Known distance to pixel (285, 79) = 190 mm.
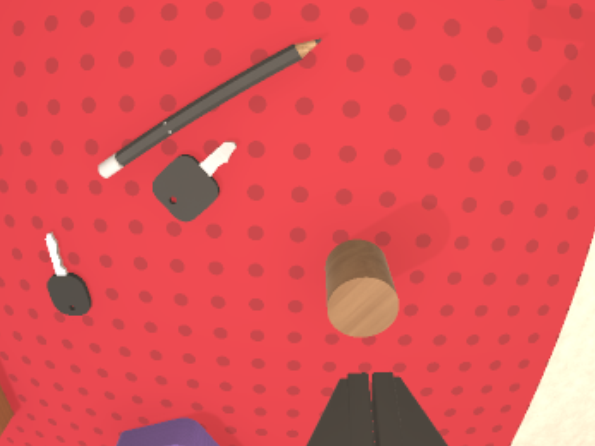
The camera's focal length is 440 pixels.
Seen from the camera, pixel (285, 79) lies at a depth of 190 mm.
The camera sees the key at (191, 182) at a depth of 207 mm.
